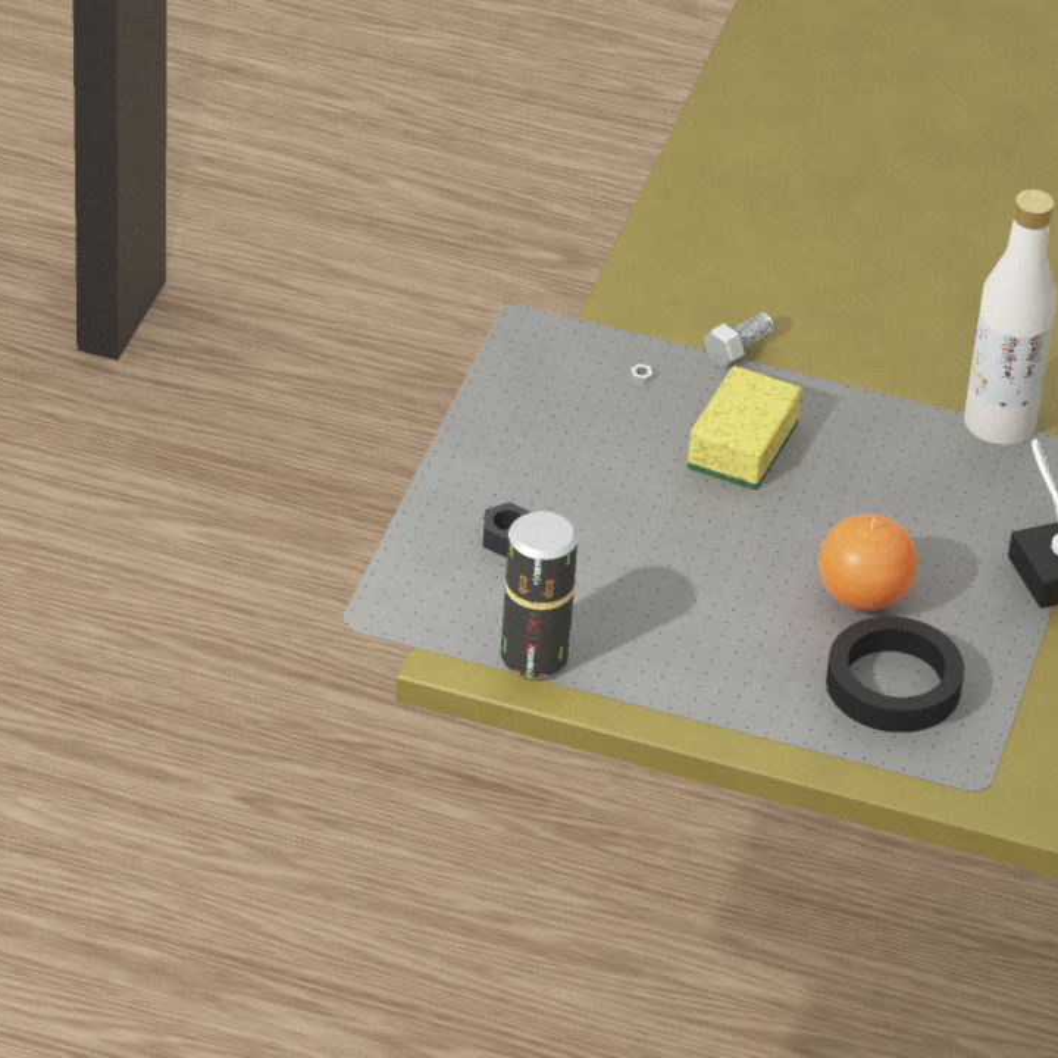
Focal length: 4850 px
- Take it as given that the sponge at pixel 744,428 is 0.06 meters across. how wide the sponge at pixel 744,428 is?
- It's 0.06 meters, as stated.
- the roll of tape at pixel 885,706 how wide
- 0.09 meters
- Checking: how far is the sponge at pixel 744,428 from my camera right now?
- 3.36 meters.
